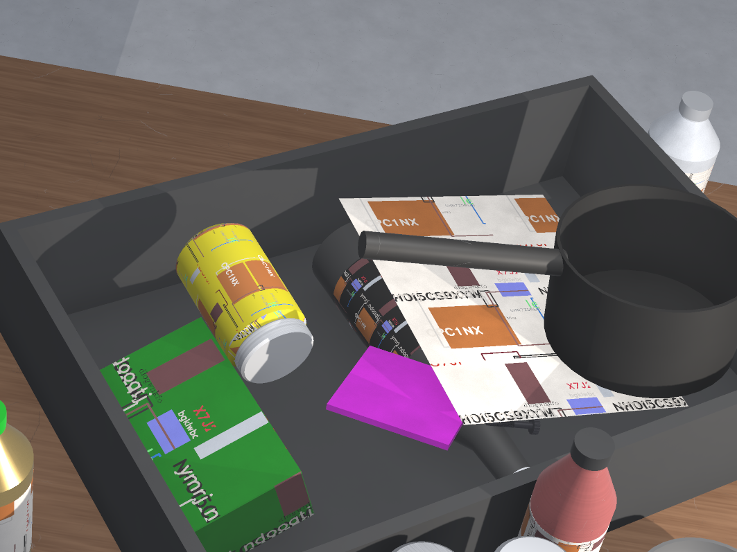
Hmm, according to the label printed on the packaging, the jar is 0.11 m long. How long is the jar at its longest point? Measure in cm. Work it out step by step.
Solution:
Real size: about 11.0 cm (as stated)
Answer: 11.0 cm
